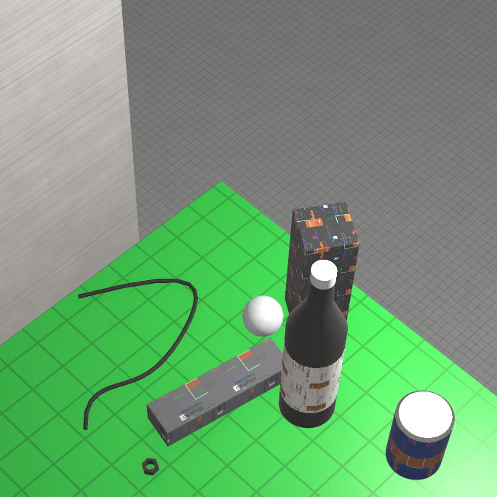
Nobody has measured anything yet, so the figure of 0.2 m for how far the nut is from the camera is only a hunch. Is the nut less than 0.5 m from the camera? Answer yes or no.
no
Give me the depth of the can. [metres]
1.5 m
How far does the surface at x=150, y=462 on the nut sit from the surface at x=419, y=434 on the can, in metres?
0.4 m
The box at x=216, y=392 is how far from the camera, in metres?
1.6 m
